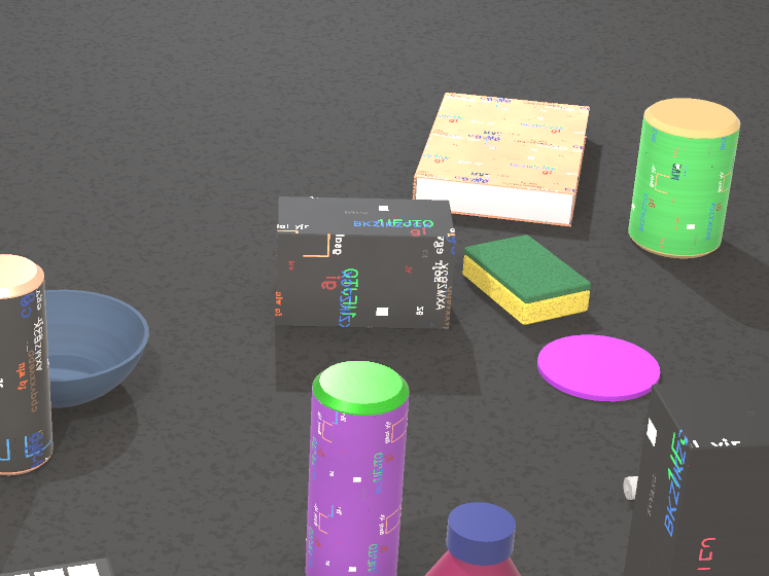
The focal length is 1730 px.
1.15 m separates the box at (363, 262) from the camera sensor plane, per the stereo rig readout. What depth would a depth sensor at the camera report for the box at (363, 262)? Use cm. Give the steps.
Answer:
Distance ≈ 115.0 cm, as given
No estimate is needed, so the answer is 115.0 cm.
